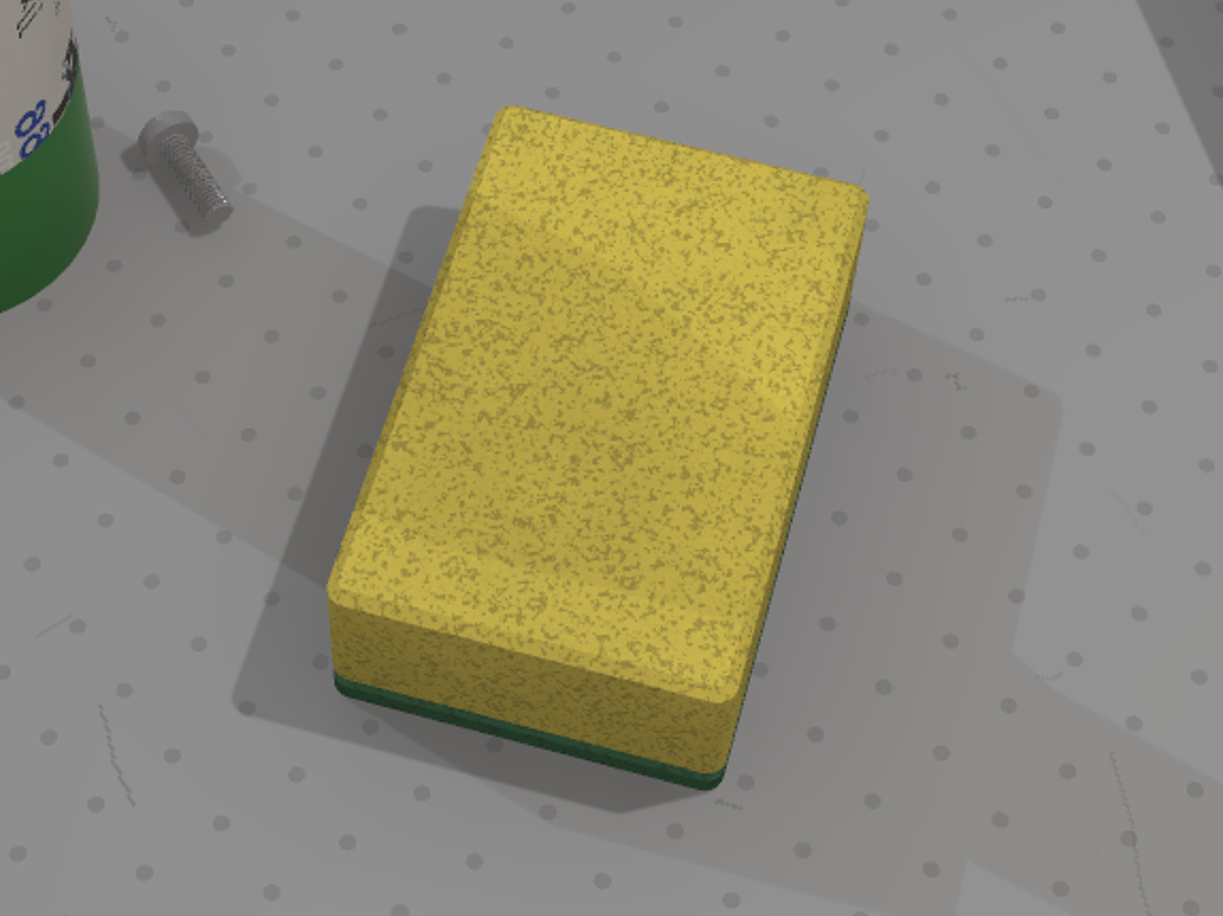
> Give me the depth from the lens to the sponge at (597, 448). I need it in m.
About 0.514 meters.
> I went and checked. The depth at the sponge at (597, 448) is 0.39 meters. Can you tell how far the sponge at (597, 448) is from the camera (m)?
0.39 meters.
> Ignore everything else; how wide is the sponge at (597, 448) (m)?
About 0.053 meters.
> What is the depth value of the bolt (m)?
About 0.441 meters.
